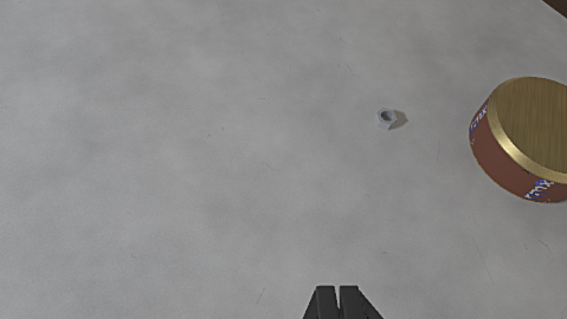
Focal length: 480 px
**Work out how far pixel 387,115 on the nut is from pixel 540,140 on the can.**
That's roughly 9.7 centimeters.

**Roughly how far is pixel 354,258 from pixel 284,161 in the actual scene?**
7.5 centimeters or so.

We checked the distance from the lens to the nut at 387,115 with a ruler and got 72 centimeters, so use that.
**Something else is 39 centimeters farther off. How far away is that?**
That would be 111 centimeters.

